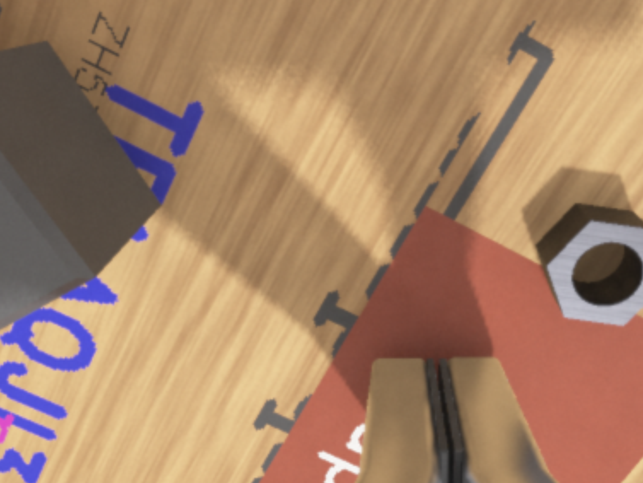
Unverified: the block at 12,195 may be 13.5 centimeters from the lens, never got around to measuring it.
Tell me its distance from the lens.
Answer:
About 7.9 centimeters.
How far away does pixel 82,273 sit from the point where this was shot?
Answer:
About 8.3 centimeters.
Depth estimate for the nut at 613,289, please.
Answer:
About 10.4 centimeters.
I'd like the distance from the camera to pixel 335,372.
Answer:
About 11.9 centimeters.
